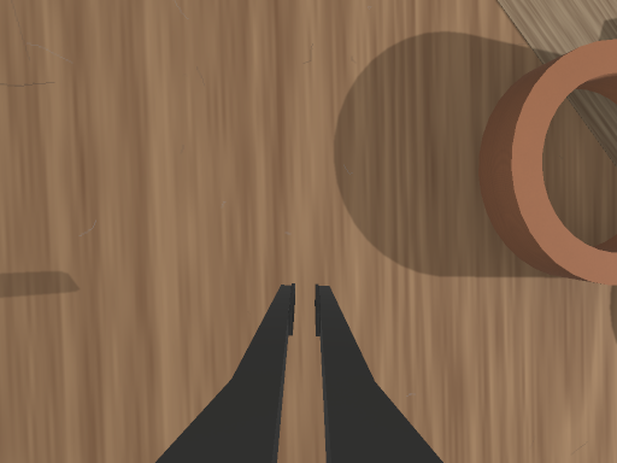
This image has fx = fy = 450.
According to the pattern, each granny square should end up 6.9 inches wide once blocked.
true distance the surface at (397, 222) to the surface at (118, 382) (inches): 5.2
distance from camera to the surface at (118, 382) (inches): 7.1
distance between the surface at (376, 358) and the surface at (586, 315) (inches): 4.2
